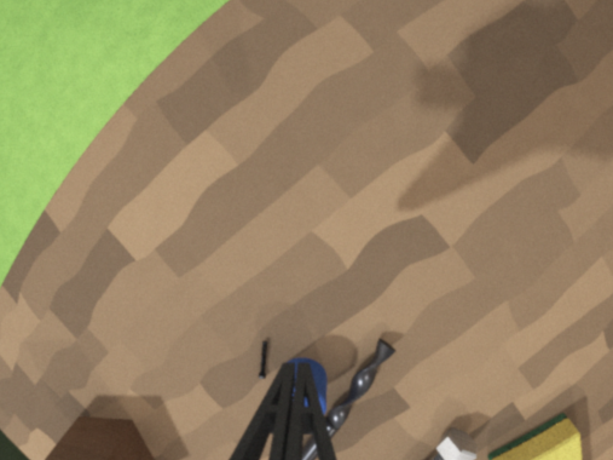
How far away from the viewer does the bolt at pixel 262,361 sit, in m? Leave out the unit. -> 0.199
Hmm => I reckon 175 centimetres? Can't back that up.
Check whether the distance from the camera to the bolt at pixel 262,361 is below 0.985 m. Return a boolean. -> True
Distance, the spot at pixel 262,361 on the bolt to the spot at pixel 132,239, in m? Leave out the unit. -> 0.101
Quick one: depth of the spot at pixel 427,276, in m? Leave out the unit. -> 0.186
